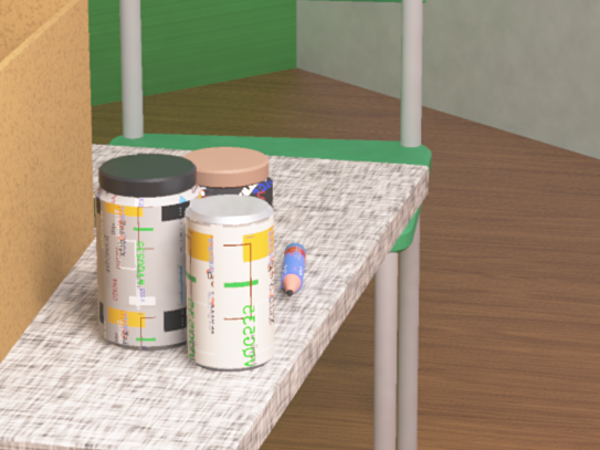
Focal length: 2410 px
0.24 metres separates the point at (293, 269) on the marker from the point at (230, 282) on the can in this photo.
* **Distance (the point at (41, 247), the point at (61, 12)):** 0.23 metres
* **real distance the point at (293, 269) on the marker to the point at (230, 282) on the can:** 0.24 metres
